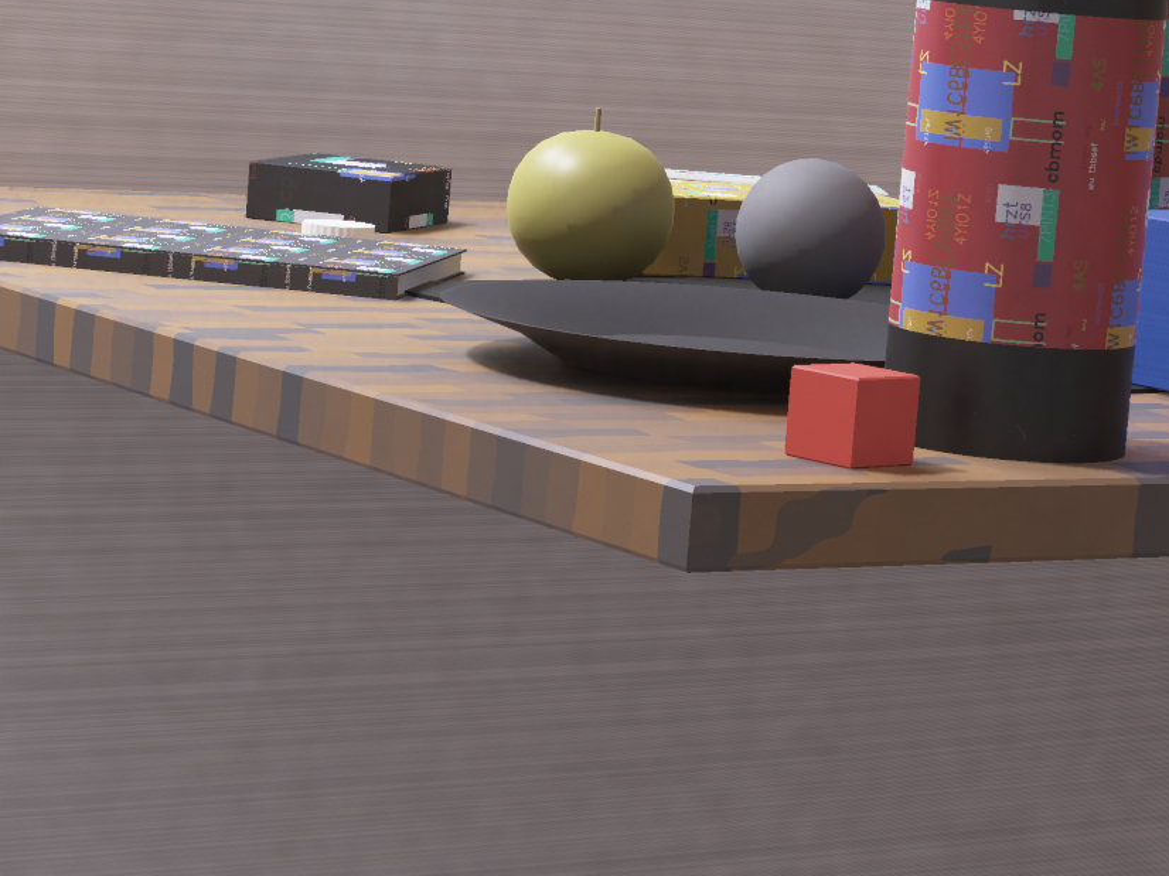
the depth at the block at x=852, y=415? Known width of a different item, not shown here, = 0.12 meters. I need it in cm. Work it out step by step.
Physical span ≈ 4.3 cm
Opposite edges: (789, 411), (916, 422)
Span in pixels = √((916 − 789)² + (422 − 411)²) = 127 px
Focal length ≈ 4320 px
Distance = focal length × physical span / span in pixels = 4320 × 4.3 / 127 = 146.3 cm
